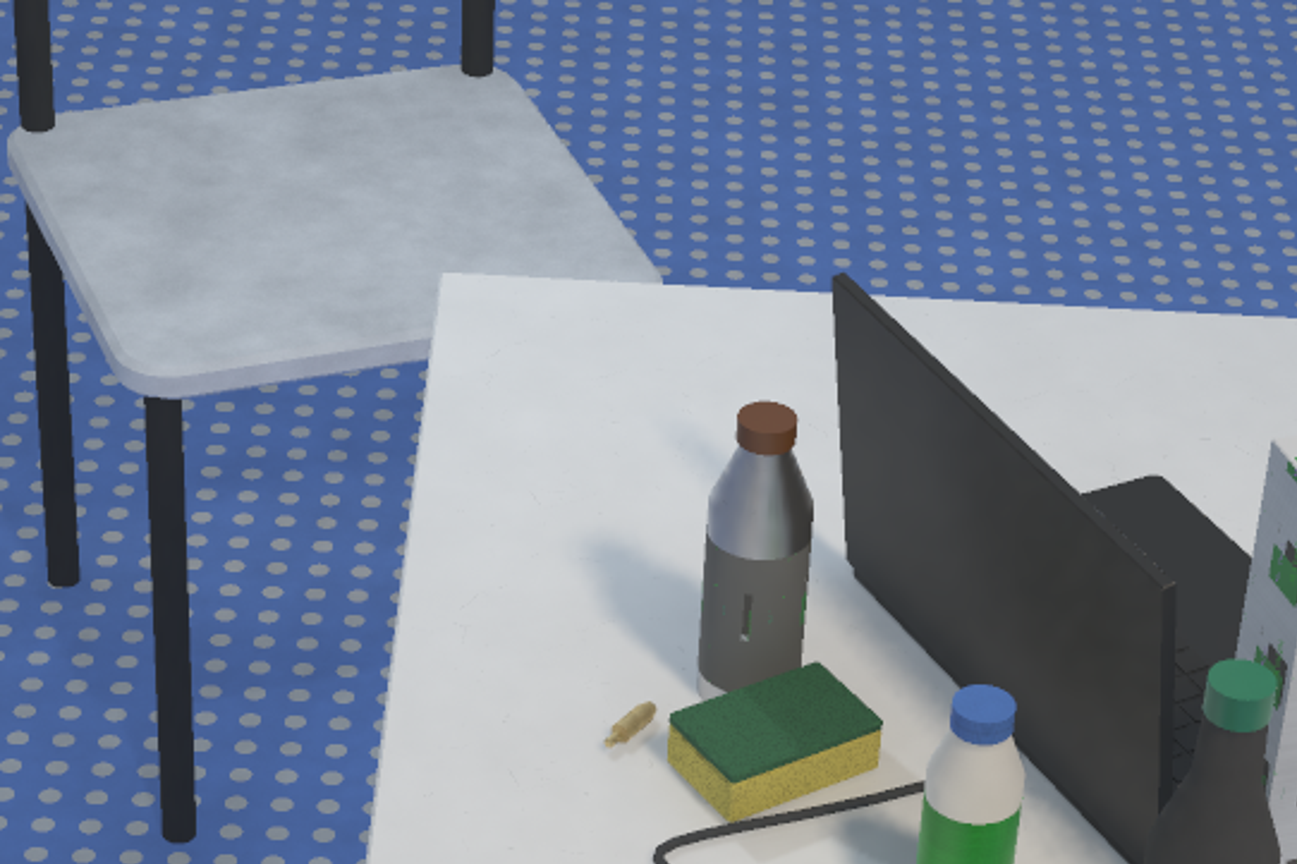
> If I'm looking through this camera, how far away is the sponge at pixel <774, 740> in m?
1.8
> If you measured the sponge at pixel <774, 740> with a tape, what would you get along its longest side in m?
0.1
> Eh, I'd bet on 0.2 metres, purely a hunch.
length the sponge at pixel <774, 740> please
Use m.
0.1
